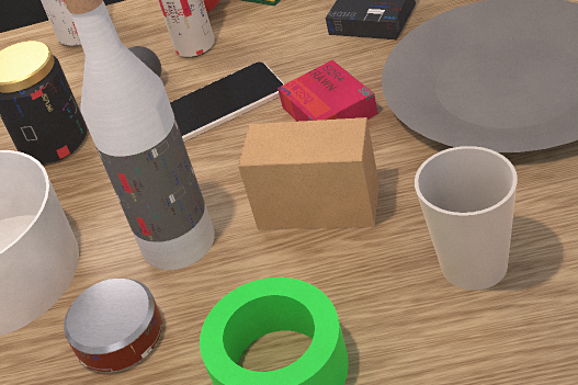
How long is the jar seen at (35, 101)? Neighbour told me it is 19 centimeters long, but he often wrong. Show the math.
Distance ≈ 105.6 cm
Opposite edges: (8, 48), (63, 157)
Apparent span = √((63 - 8)² + (157 - 48)²) = 122 px
Focal length ≈ 930 px
True span = distance × apparent span / focal length = 105.6 × 122 / 930 = 13.9 cm
